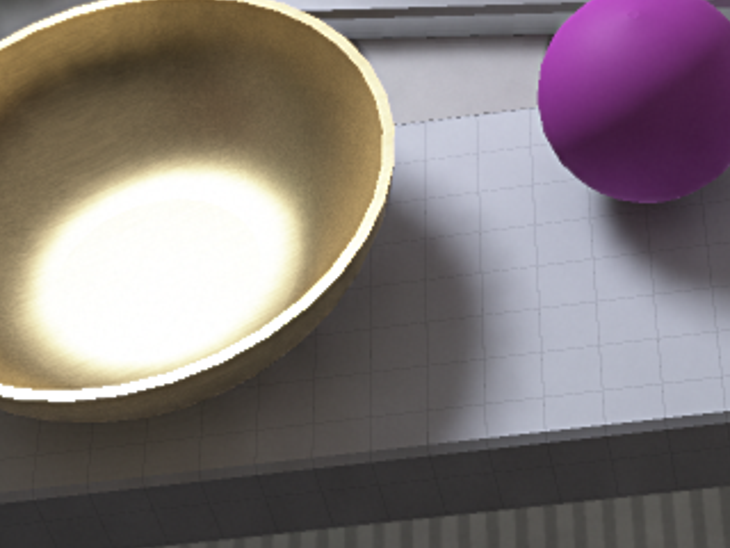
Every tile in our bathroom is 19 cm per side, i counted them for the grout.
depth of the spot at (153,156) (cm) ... 71.5
